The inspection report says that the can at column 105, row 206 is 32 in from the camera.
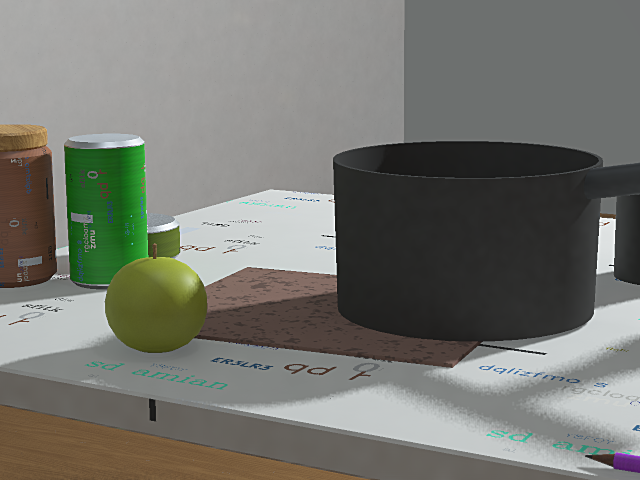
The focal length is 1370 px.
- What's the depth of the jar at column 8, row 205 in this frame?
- The distance between the lens and the jar at column 8, row 205 is 32 in.
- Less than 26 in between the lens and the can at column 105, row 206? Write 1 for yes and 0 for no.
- 0
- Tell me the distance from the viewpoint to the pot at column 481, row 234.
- The z-distance from the camera to the pot at column 481, row 234 is 27 in.
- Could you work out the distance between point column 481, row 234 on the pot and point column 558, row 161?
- The distance from point column 481, row 234 on the pot to point column 558, row 161 is 5 in.
